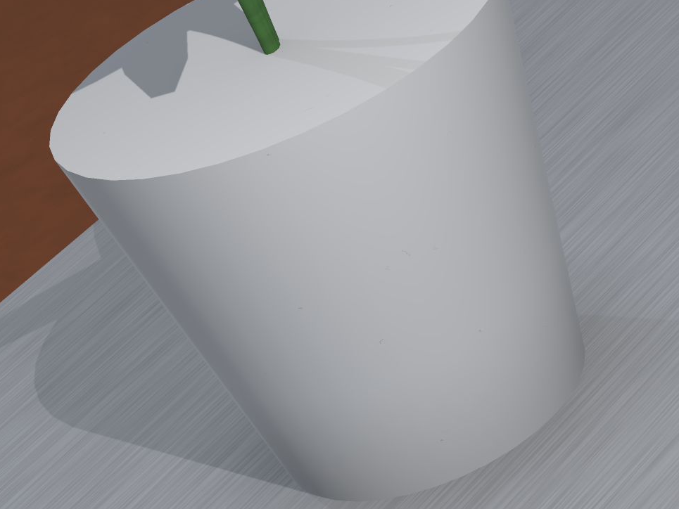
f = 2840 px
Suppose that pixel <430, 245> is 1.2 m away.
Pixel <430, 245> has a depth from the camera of 1.2 m.
